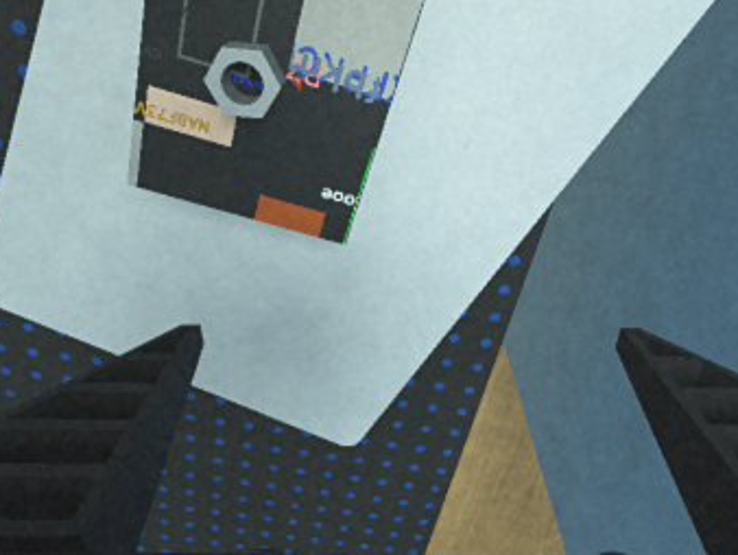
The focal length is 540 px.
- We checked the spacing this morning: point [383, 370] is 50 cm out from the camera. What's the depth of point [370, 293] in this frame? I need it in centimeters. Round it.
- Approximately 45 cm
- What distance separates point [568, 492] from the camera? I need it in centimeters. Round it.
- Approximately 117 cm
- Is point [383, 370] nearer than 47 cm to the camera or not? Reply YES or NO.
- NO
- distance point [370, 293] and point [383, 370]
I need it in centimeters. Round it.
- Approximately 9 cm
